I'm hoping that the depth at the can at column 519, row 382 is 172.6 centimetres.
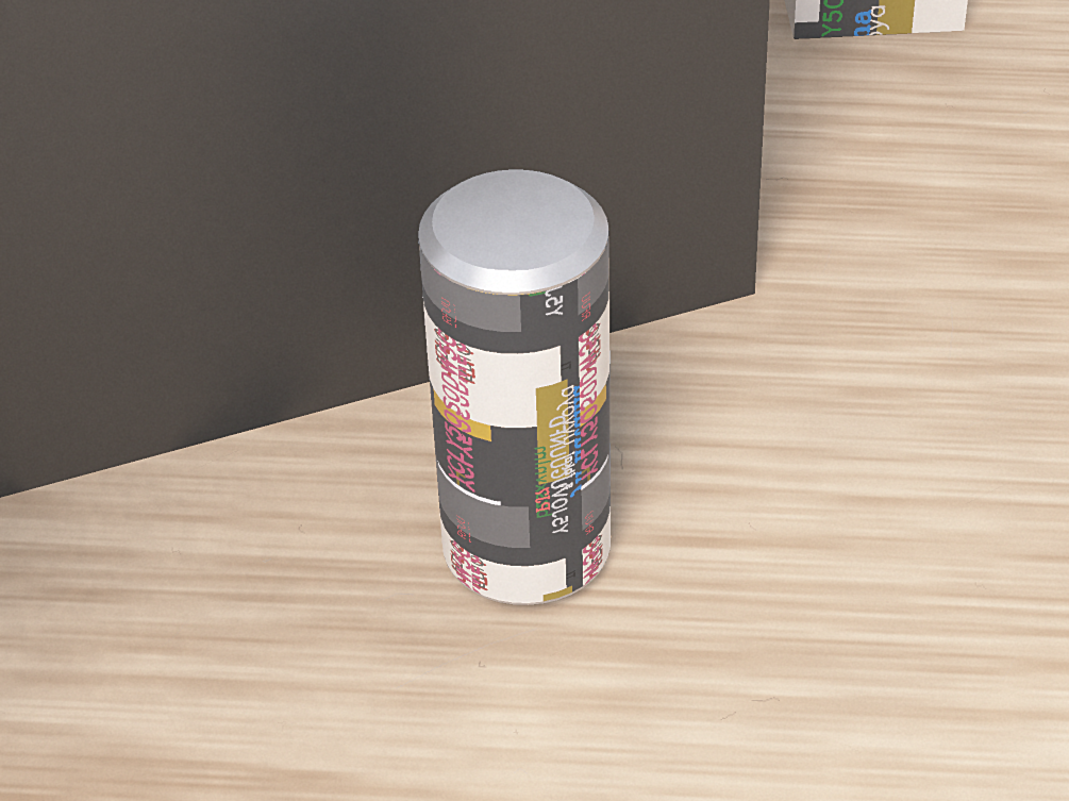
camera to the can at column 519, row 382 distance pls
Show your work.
Actual span ≈ 5.2 cm
Edges: (430, 387), (608, 386)
Span in the image = √((608 - 430)² + (387 - 386)²) = 178 px
Focal length ≈ 2380 px
Depth = focal length · actual span / span in the image = 2380 · 5.2 / 178 = 69.5 cm
